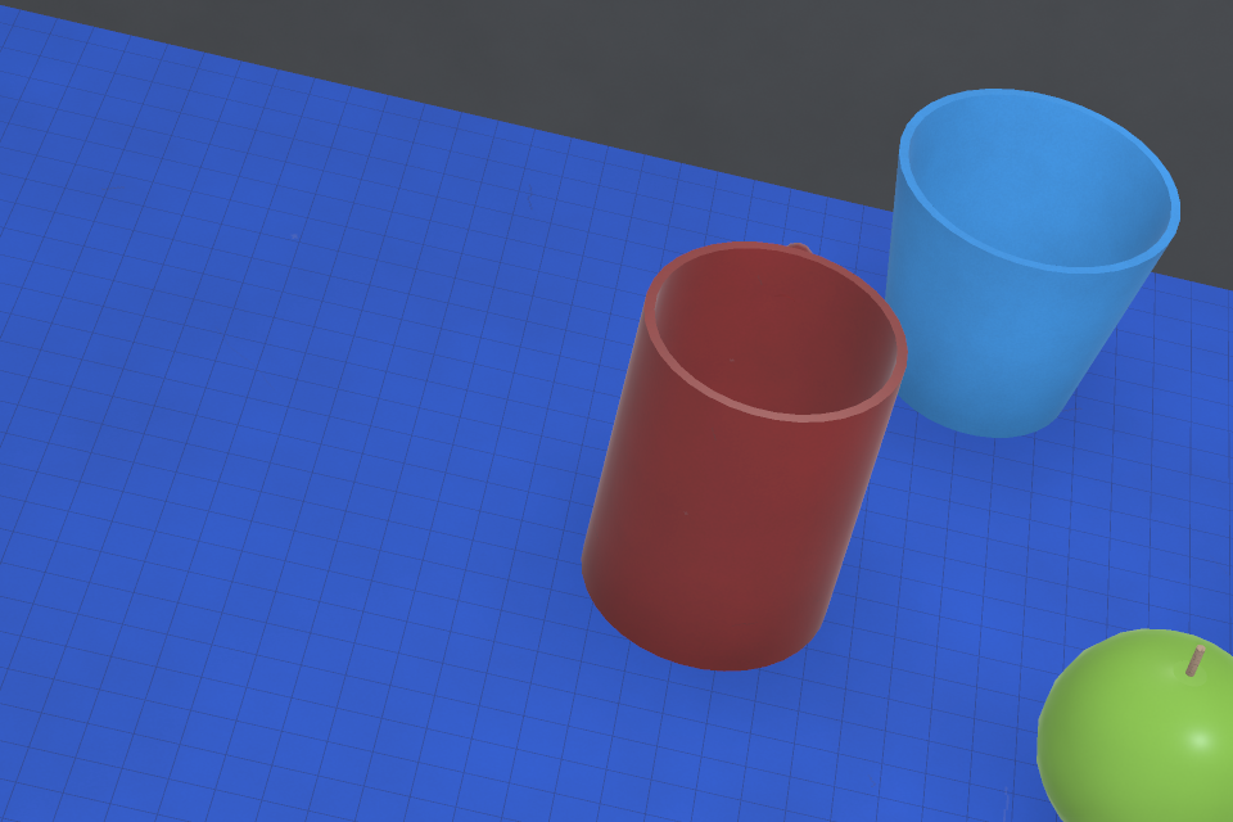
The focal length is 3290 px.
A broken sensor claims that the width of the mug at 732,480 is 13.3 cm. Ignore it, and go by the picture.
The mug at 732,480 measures 7.3 cm across.
